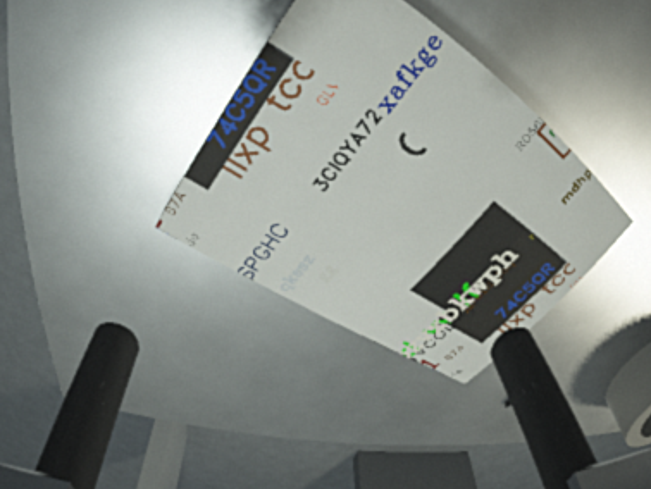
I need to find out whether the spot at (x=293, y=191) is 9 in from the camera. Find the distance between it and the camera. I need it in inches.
8 in
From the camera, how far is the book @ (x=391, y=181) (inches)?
8 in
